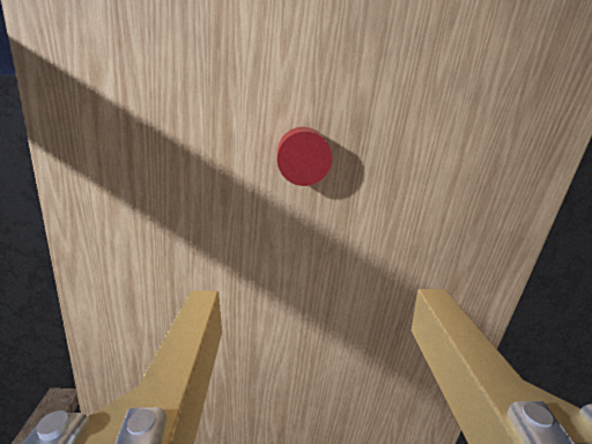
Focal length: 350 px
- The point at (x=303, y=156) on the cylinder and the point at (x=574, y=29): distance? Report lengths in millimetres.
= 247
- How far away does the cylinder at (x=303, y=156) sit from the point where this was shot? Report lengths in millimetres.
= 296
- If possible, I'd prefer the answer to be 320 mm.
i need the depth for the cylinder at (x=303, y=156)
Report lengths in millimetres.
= 296
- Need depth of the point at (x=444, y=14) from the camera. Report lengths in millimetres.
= 281
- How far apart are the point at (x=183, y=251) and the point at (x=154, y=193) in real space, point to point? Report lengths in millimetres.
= 65
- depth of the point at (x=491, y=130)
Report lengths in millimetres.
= 321
